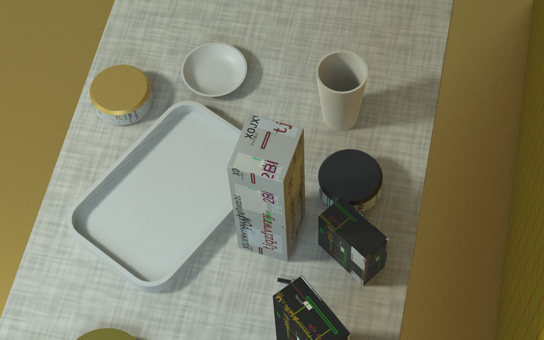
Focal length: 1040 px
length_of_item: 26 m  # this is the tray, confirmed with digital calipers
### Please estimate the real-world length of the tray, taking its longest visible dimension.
I think there's been a mix-up: it looks like 26 centimetres, not 26 m.

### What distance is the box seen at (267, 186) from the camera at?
roughly 119 centimetres

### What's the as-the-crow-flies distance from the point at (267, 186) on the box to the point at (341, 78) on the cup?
roughly 29 centimetres

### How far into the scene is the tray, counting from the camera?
roughly 140 centimetres

